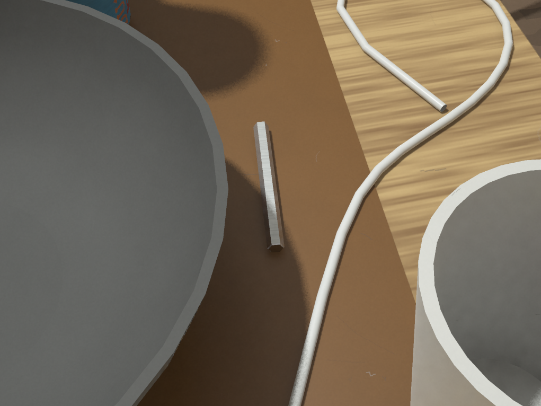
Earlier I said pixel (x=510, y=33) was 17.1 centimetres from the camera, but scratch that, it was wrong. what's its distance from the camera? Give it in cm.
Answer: about 29.9 centimetres
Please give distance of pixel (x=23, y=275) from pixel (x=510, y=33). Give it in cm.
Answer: about 21.7 centimetres
